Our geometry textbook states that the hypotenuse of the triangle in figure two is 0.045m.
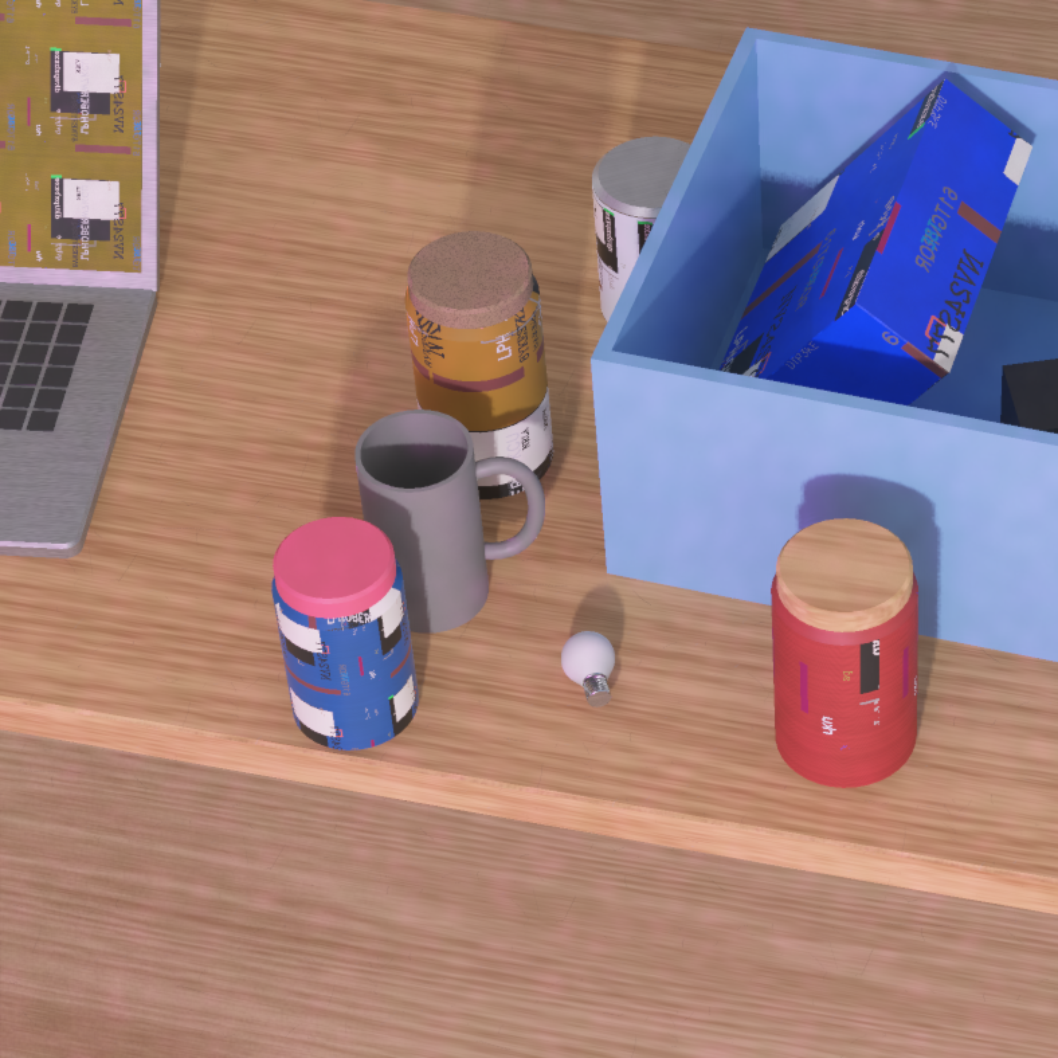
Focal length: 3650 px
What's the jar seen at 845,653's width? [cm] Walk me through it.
Distance ≈ 193.5 cm
Endpoints: (774, 653), (917, 653)
Size in the image = 917 − 774 = 143 px
True size = distance × size in the image ÷ focal length = 193.5 × 143 ÷ 3650 = 7.6 cm
